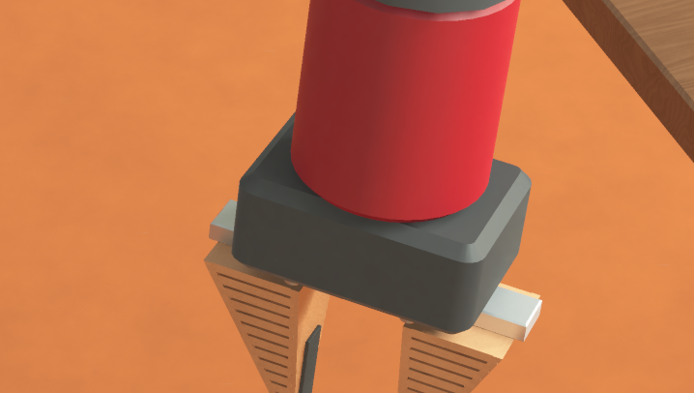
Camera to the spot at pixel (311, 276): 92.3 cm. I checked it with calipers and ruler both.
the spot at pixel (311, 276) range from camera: 92.3 cm
